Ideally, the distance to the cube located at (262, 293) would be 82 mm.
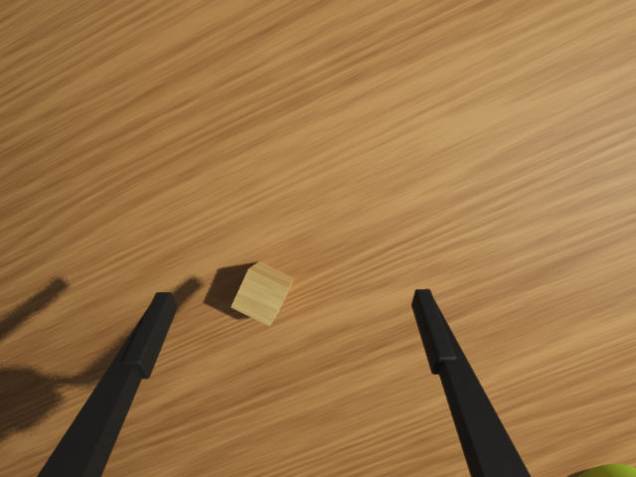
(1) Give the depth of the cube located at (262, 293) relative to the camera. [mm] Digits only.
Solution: 273
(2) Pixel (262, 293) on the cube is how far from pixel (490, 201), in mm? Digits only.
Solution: 208
